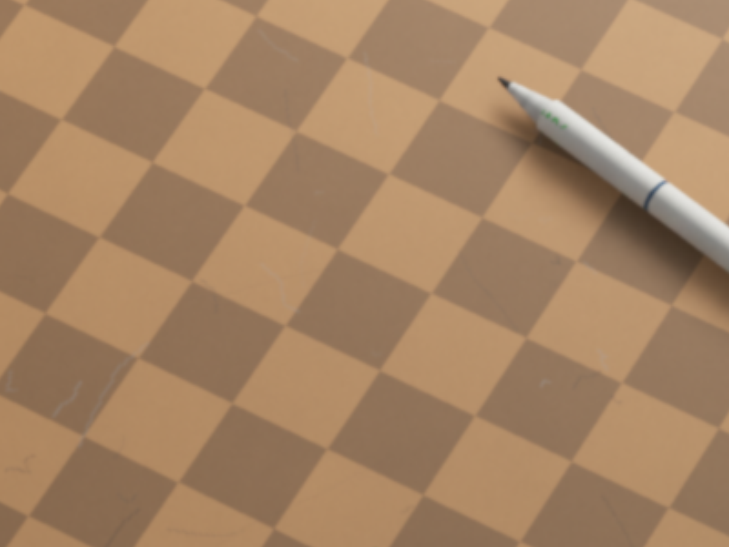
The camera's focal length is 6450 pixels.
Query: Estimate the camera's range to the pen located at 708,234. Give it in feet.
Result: 6
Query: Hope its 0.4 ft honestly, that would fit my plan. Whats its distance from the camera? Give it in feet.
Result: 6
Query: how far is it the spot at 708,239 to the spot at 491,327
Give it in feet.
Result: 0.2
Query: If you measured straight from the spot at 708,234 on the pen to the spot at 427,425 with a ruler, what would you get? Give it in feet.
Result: 0.3
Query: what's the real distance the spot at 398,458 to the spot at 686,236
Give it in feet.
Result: 0.4
